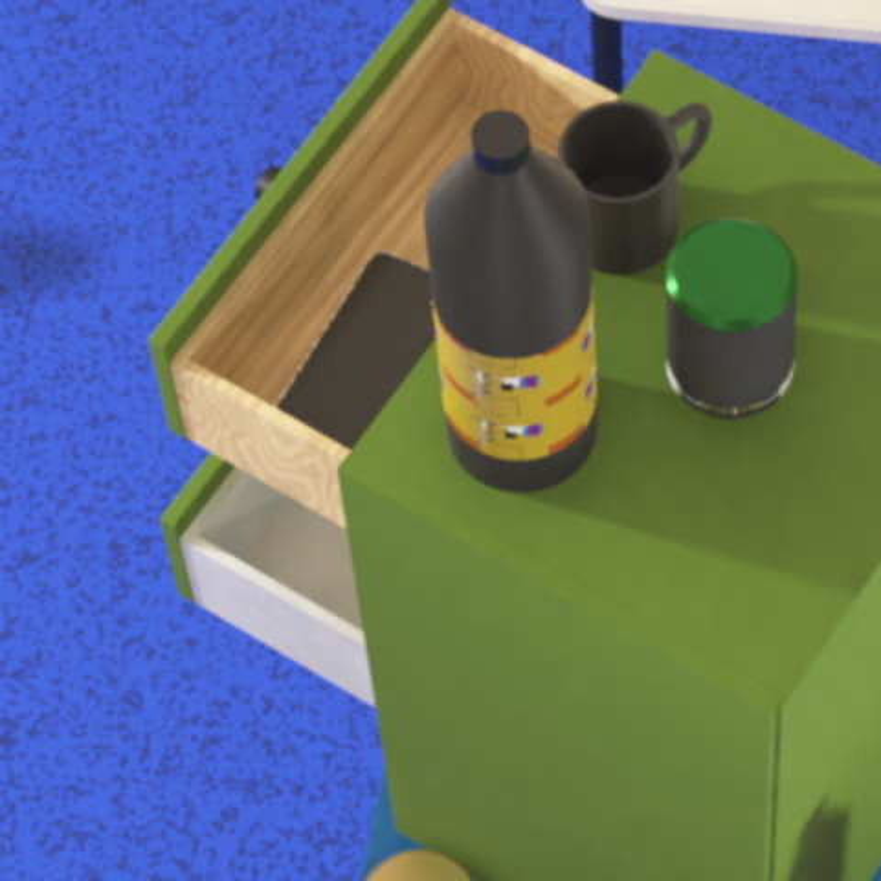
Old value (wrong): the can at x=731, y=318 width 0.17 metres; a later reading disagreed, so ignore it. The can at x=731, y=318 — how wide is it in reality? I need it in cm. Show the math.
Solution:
Depth ≈ 227.7 cm
Opposite edges: (667, 318), (795, 318)
Size in pixels = 795 − 667 = 128 px
Focal length ≈ 4040 px
Physical size = depth × size in pixels / focal length = 227.7 × 128 / 4040 = 7.2 cm
